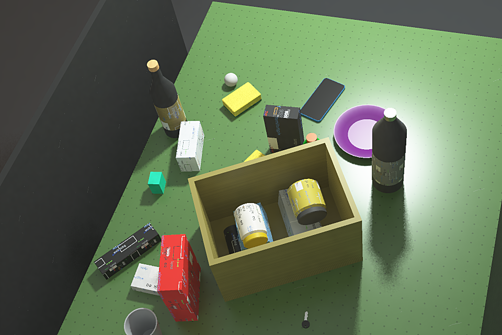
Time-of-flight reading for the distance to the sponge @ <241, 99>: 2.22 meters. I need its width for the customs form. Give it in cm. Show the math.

Distance from the camera = 222.0 cm (your figure)
Edge pixels: (235, 90), (248, 109)
Apparent size = √((248 - 235)² + (109 - 90)²) = 23 px
Focal length ≈ 720 px
Real size = distance from the camera · apparent size / focal length = 222.0 · 23 / 720 = 7.1 cm
